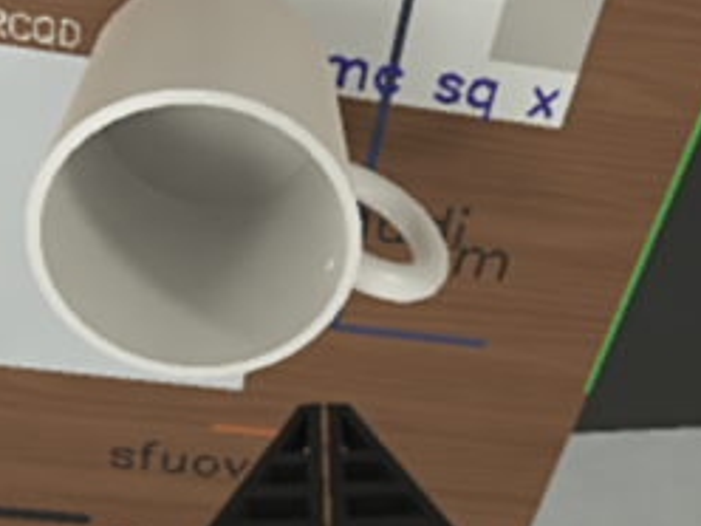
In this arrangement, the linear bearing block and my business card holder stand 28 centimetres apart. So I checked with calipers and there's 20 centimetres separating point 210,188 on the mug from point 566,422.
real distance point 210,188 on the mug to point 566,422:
20 centimetres.
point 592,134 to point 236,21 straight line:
15 centimetres.
